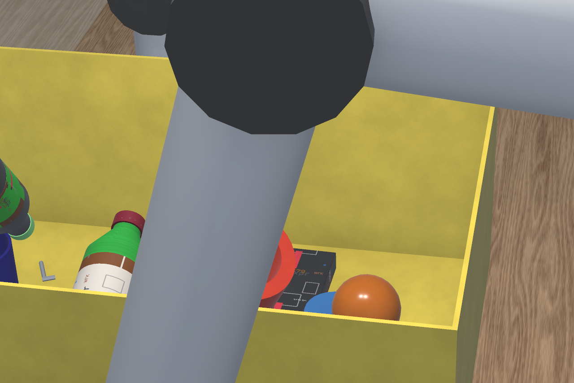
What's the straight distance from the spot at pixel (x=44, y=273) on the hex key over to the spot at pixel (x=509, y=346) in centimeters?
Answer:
50
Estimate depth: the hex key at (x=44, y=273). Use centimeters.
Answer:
152
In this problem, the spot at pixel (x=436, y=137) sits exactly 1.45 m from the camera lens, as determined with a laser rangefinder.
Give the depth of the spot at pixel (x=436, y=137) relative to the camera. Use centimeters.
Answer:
145
